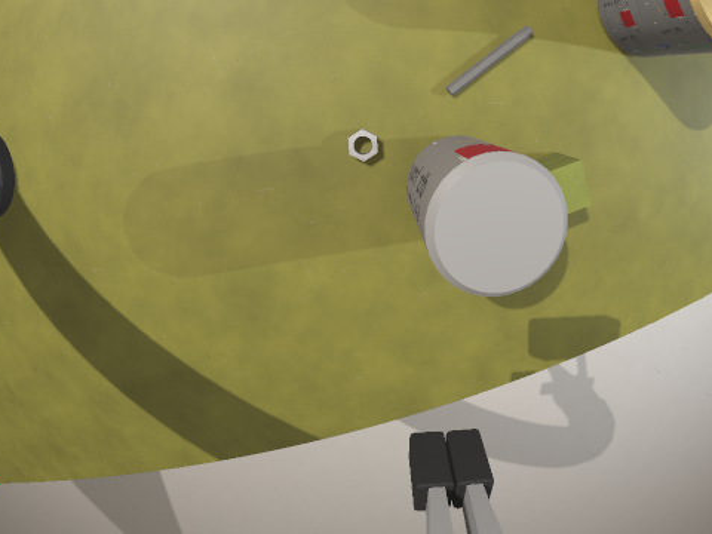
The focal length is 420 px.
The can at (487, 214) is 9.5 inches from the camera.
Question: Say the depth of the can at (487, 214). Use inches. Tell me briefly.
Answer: The depth is 9.5 inches.

